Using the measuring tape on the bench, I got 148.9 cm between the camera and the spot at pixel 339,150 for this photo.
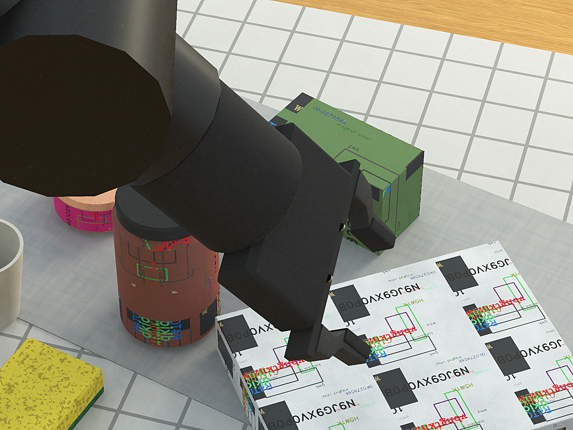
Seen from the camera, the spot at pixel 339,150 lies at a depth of 148.9 cm.
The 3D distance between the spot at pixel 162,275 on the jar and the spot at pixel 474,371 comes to 24.8 cm.
